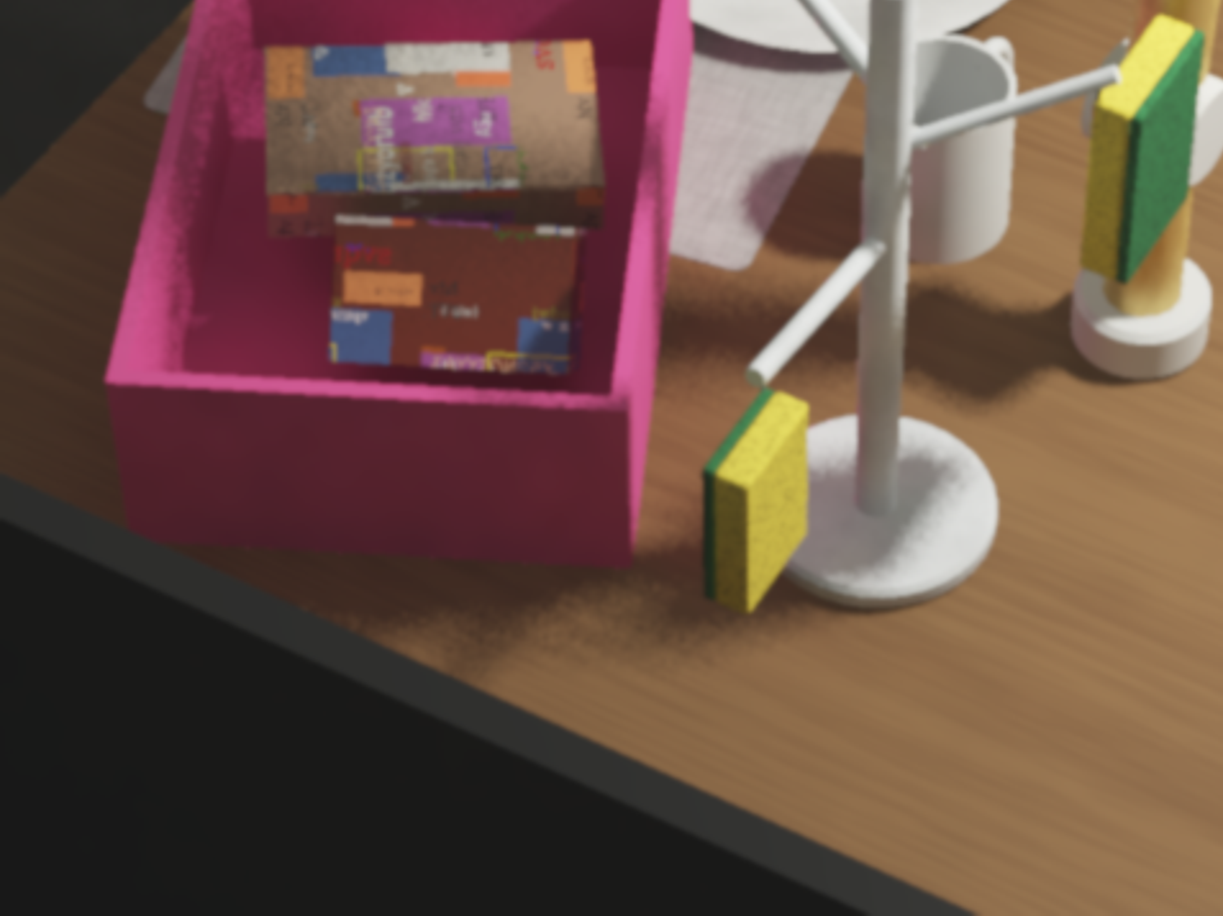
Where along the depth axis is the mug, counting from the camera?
Roughly 238 cm.
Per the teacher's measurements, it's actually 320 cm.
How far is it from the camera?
The stated value is 320 cm.
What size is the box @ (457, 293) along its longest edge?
17 cm.
